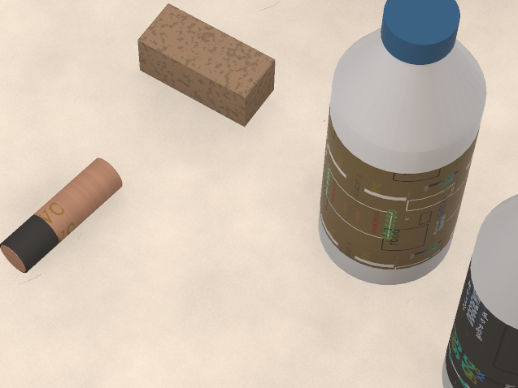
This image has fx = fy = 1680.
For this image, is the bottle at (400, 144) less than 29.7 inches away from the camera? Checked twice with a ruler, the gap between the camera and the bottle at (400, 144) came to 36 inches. No.
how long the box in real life 3.6 inches.
